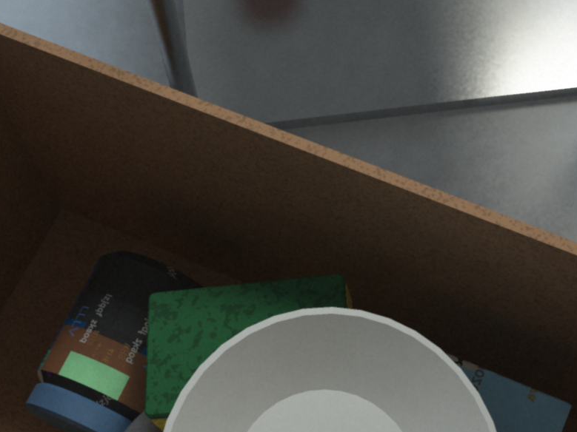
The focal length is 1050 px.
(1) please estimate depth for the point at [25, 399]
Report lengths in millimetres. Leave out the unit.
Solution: 651
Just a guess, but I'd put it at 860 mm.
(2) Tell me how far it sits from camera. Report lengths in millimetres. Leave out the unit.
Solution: 651
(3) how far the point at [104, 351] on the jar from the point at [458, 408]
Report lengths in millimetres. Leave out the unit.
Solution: 188
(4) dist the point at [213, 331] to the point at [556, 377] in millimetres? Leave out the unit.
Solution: 201
